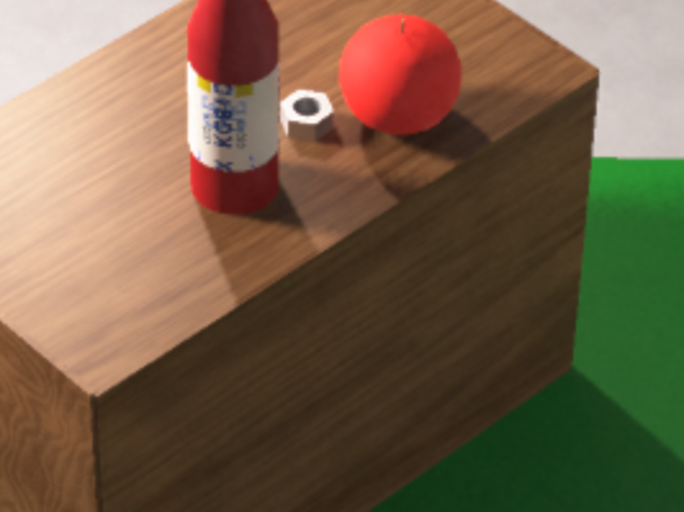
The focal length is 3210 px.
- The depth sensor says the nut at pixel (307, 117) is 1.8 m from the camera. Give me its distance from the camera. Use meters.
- 1.8 m
